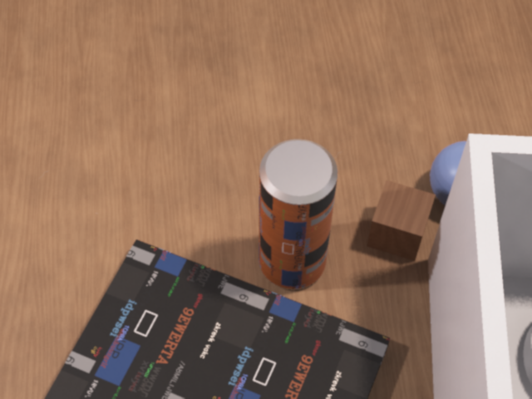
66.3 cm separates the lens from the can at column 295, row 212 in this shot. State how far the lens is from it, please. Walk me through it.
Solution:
Depth ≈ 66.3 cm, as given
There's nothing to calculate: the depth is 66.3 cm.
